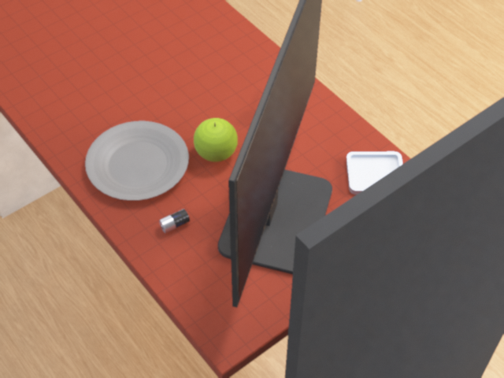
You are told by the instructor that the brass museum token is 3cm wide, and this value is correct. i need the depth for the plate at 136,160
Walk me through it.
True span ≈ 19.4 cm
Opposite edges: (86, 160), (187, 160)
Span in the image = 187 - 86 = 101 px
Focal length ≈ 830 px
Distance from the camera = focal length · true span / span in the image = 830 · 19.4 / 101 = 159.4 cm
